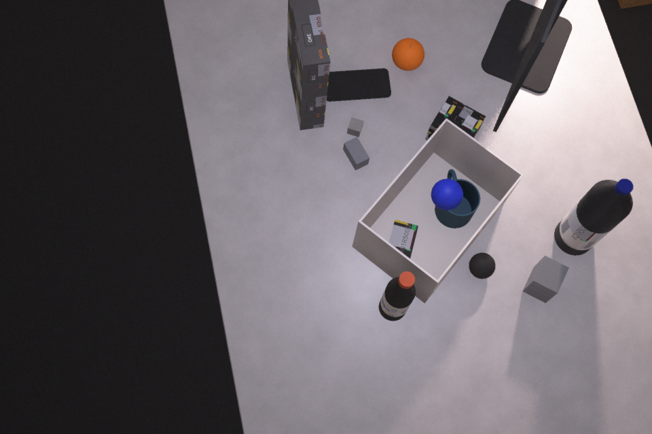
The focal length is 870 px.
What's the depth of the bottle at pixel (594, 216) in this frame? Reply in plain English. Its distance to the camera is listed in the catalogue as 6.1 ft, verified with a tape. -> 6.1 ft from the camera.
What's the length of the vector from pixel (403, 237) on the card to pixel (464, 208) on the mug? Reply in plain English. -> 0.5 ft
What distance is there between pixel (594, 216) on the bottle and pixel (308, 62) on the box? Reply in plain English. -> Straight line: 2.3 ft.
